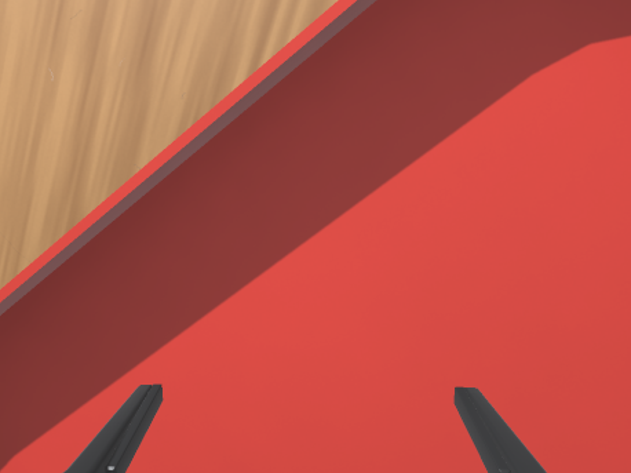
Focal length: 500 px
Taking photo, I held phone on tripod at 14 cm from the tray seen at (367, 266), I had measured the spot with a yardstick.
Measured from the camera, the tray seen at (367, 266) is 14 cm away.
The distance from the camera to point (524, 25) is 12.2 cm.
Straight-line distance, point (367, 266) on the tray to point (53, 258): 8.2 cm.
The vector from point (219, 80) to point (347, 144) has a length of 3.8 cm.
